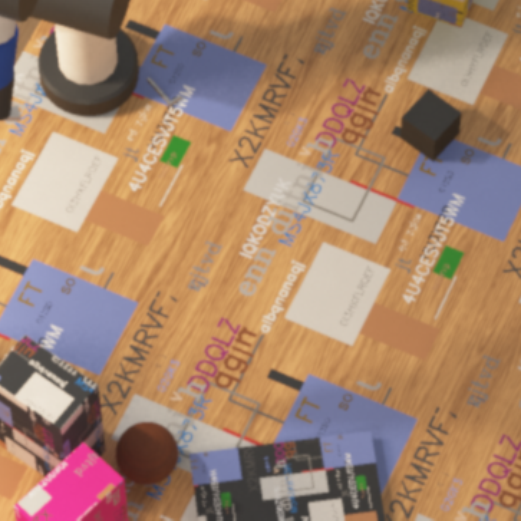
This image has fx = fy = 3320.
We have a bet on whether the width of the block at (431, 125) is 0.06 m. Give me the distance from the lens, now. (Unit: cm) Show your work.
Real span: about 5.8 cm
Endpoints: (409, 109), (451, 140)
Apparent span = sqrt((451 - 409)^2 + (140 - 109)^2) = 52 px
Depth = focal length * real span / apparent span = 3320 * 5.8 / 52 = 370.3 cm
